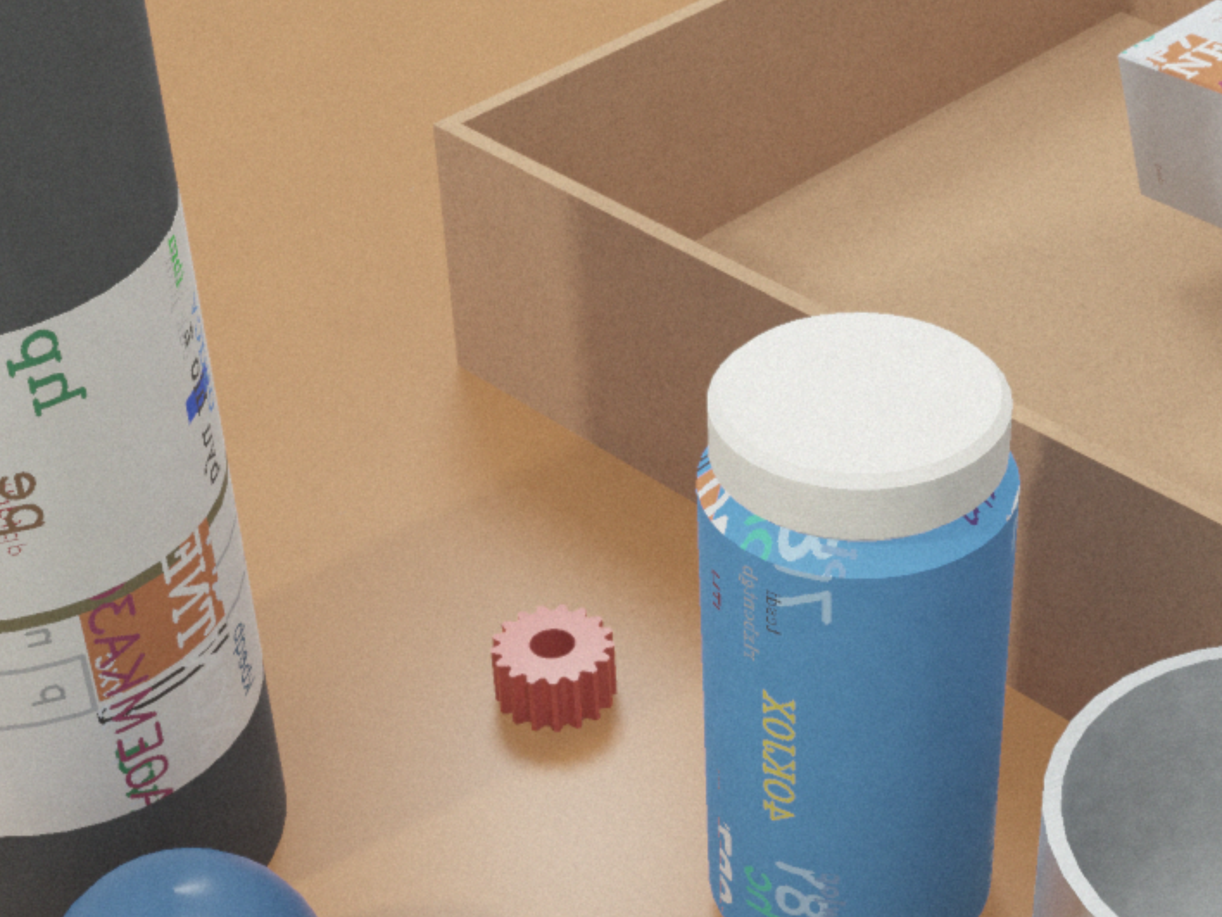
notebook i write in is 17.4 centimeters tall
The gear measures 2.8 centimeters across.
